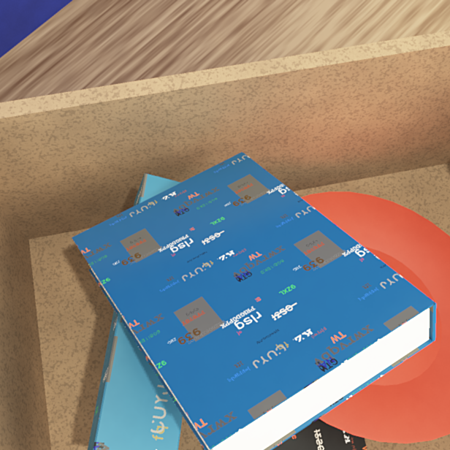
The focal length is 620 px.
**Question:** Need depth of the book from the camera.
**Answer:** About 0.304 m

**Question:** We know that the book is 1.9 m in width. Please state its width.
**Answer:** 1.9 m can't be right. It looks like about 0.124 m.

